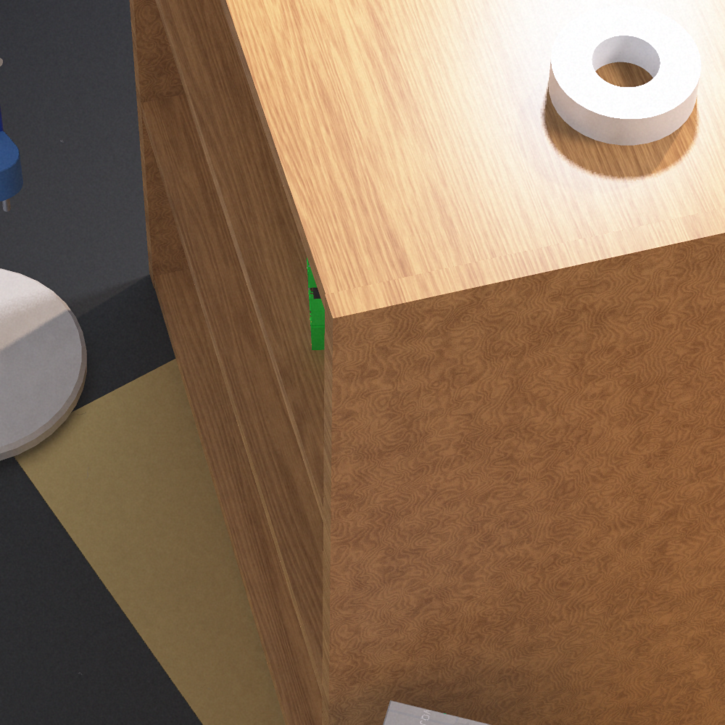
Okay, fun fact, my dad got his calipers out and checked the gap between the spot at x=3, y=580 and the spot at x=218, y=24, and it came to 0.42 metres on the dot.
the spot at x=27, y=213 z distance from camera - 2.05 metres.
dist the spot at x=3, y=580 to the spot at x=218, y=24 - 0.42 metres.
